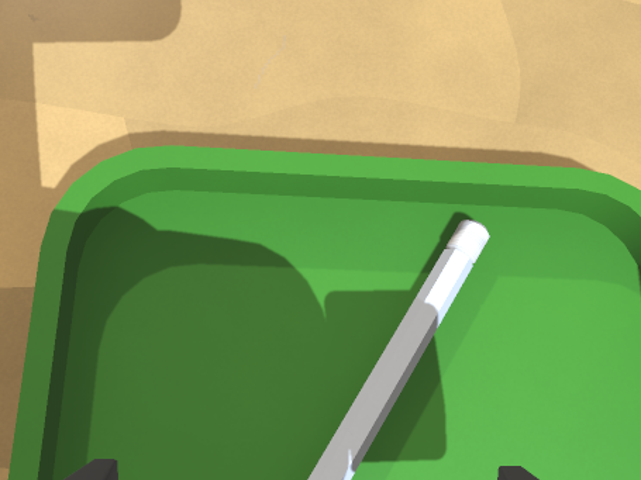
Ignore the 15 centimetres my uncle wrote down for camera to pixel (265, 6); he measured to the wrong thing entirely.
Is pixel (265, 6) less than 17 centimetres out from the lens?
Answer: nope
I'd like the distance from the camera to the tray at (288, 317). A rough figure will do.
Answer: around 17 centimetres
